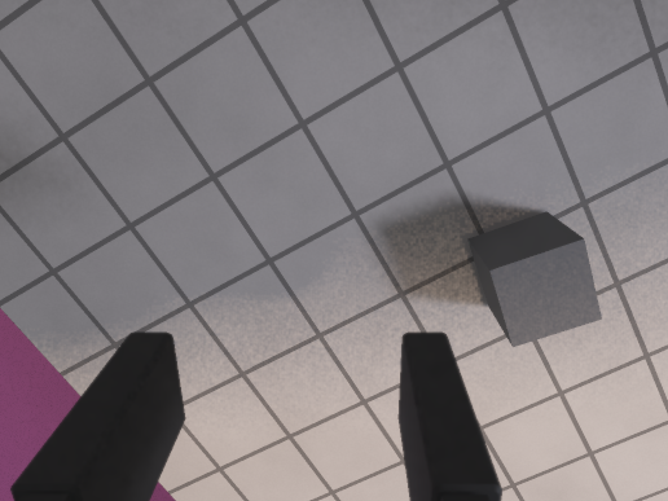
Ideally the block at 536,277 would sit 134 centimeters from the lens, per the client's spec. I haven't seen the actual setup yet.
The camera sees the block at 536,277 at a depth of 14.6 centimeters.
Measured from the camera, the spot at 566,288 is 14.7 centimeters away.
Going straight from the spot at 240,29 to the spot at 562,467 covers 20.9 centimeters.
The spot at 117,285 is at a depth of 18 centimeters.
